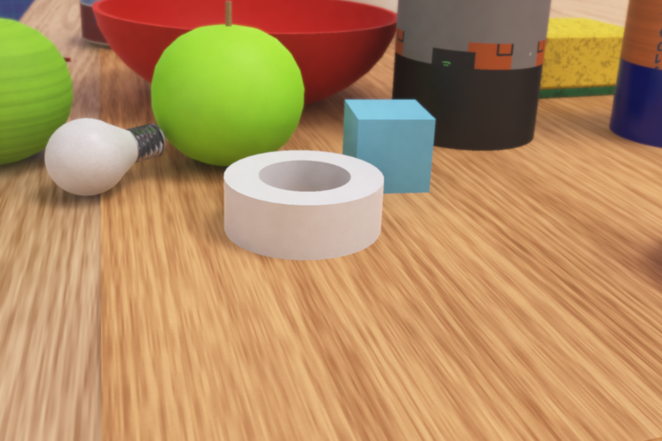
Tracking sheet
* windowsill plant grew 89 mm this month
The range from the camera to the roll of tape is 234 mm.
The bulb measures 25 mm across.
